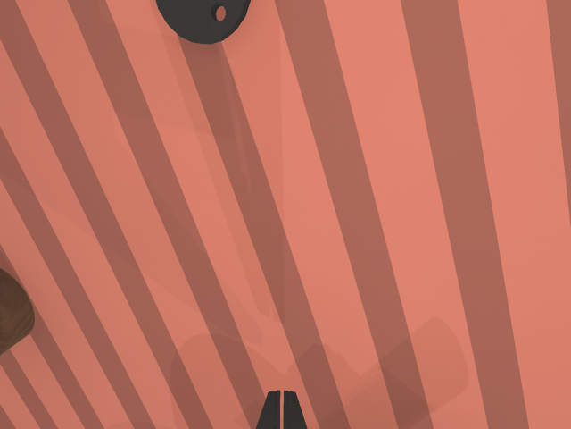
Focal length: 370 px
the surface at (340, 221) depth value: 4 inches
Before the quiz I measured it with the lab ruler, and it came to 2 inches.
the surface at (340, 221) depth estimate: 2 inches
